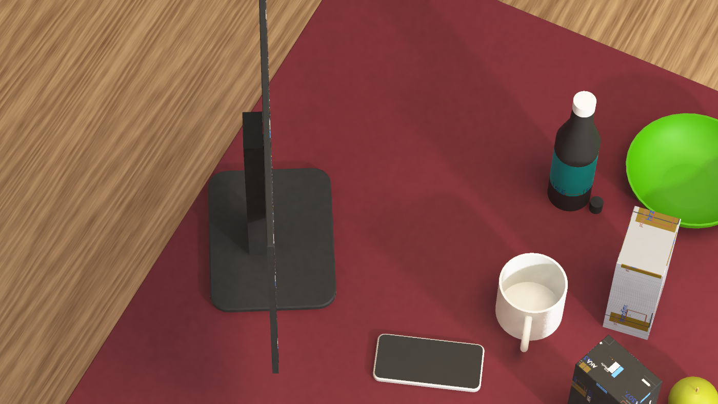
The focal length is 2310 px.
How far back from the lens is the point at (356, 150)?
Along the camera's viewing axis, the point at (356, 150) is 3.24 metres out.

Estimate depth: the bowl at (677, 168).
In camera coordinates, the bowl at (677, 168) has a depth of 3.23 metres.

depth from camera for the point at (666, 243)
The range from the camera to the point at (666, 243) is 2.97 metres.

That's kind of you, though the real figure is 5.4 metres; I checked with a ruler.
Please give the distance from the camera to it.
The camera depth at the point at (666, 243) is 5.4 metres.

